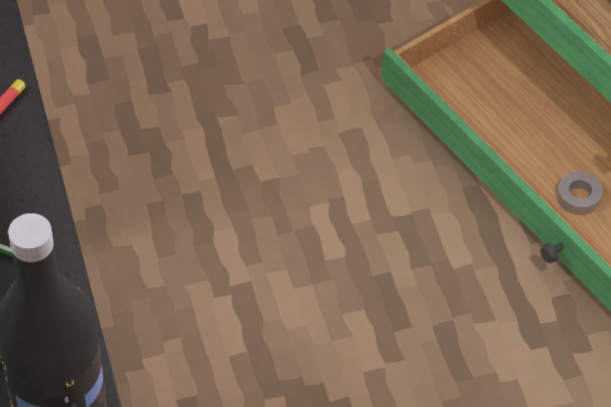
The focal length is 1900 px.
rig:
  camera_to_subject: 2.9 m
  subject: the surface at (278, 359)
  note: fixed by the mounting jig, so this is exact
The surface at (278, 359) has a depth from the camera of 2.9 m.
